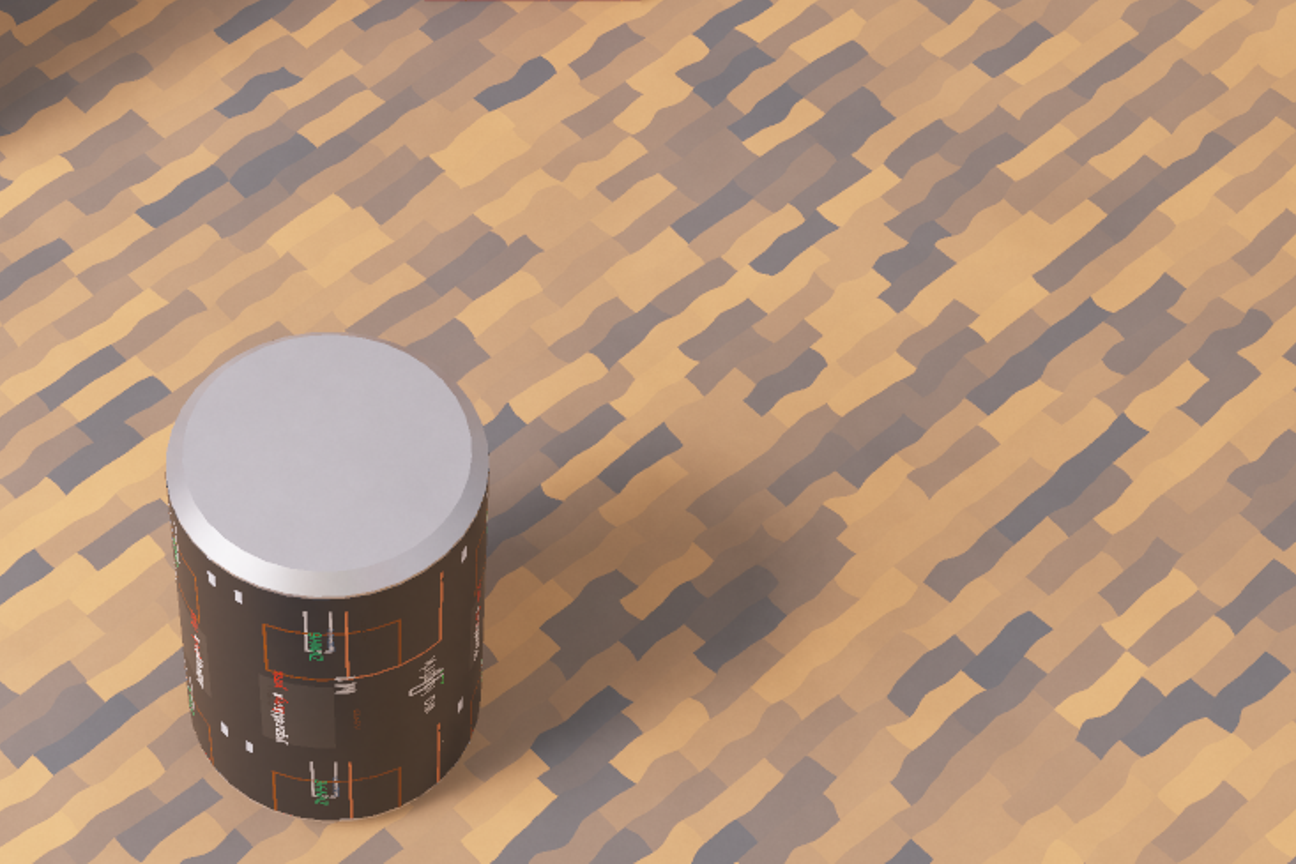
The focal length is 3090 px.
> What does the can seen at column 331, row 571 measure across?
Around 0.072 m, I'd say.
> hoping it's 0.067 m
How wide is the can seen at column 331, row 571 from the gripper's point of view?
I'd say 0.072 m.
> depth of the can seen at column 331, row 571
Depth: 0.683 m.
